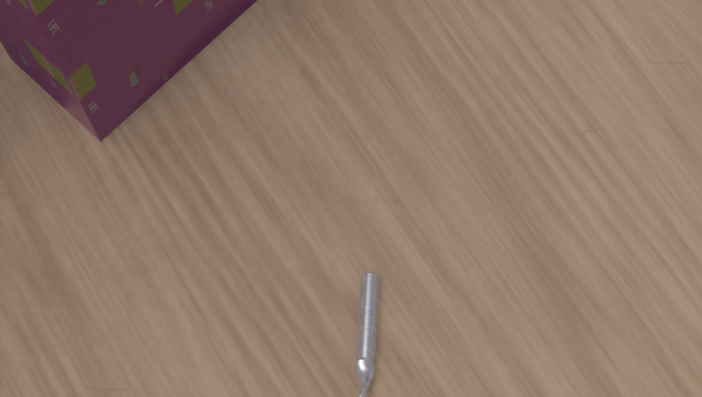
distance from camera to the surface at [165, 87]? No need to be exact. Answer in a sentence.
Relative to the camera, the surface at [165, 87] sits at a depth of 18 in.
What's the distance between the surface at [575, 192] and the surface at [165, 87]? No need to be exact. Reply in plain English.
Straight-line distance, the surface at [575, 192] to the surface at [165, 87]: 7 in.
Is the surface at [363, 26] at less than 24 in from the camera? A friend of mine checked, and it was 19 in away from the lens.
Yep
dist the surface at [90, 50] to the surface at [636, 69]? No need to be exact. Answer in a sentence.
Going straight from the surface at [90, 50] to the surface at [636, 69] covers 9 in.
